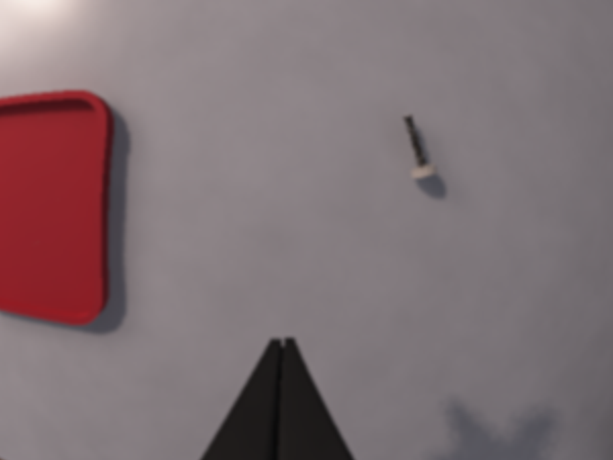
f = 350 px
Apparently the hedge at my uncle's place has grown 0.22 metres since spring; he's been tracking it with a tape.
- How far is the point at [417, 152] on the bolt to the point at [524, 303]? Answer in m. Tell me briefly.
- Roughly 0.187 metres in a straight line.
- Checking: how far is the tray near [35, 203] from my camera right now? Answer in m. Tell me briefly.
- Around 0.22 metres.
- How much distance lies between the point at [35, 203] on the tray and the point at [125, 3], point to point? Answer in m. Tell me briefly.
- About 0.174 metres.
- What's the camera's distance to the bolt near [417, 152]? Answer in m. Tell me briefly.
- That's 0.239 metres.
